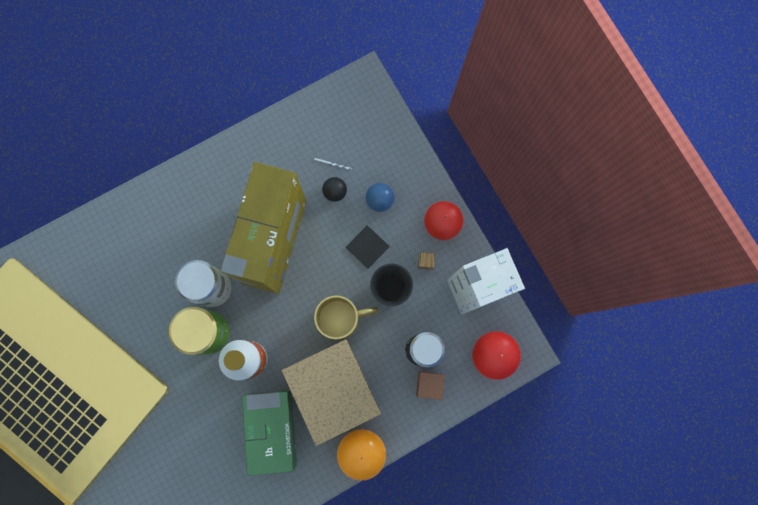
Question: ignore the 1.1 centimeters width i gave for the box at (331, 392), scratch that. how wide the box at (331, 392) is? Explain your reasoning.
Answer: Distance: about 109.3 cm
Edges: (298, 407), (363, 377)
Apparent size = sqrt((363 - 298)^2 + (407 - 377)^2) = 72 px
Focal length: about 700 px
Real size = distance * apparent size / focal length = 109.3 * 72 / 700 = 11.2 cm
